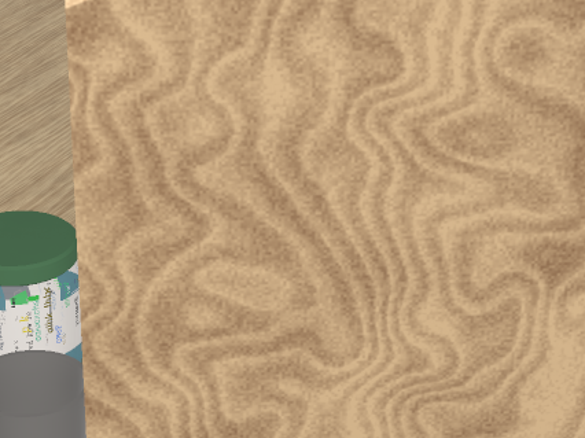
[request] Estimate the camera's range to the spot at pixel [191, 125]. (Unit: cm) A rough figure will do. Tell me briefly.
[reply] Its depth is about 73 cm.
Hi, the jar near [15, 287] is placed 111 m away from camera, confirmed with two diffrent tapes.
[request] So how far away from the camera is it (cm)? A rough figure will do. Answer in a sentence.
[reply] It looks closer to 111 cm, so I'd double-check that 111 m.
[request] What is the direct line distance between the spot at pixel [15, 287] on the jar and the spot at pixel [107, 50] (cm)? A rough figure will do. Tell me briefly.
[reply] My estimate is 43 cm.
